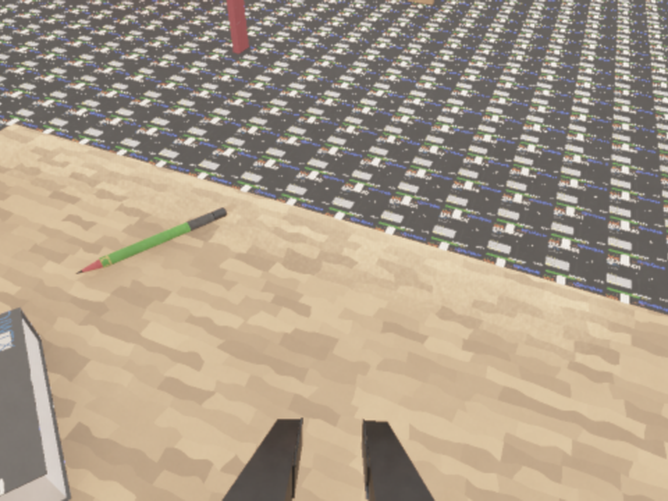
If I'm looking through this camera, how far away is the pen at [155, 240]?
around 15.9 in
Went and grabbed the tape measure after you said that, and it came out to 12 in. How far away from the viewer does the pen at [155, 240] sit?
12 in
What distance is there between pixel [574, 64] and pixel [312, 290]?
around 75.9 in
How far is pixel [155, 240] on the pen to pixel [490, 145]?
around 49.9 in
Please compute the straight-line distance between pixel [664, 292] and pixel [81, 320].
around 43.5 in
